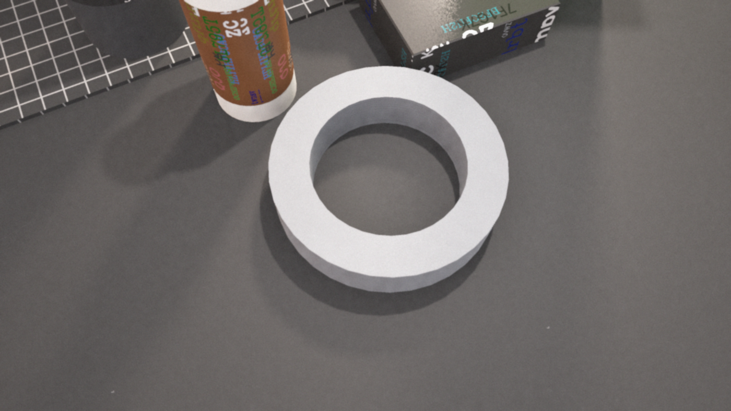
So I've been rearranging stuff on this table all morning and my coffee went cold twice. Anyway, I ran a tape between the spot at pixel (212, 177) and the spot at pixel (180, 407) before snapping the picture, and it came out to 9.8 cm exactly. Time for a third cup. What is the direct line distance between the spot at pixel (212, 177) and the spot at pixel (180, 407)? 9.8 cm.
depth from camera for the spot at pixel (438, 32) 25.5 cm.
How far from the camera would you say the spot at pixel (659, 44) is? 28.6 cm.
